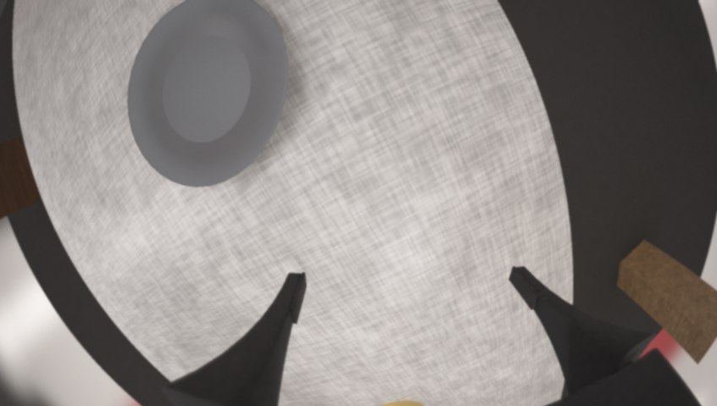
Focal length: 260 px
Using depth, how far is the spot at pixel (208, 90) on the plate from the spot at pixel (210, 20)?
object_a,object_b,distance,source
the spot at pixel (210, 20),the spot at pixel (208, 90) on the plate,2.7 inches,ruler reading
It comes to 2.7 inches.
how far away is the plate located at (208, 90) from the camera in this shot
The depth is 8 inches.
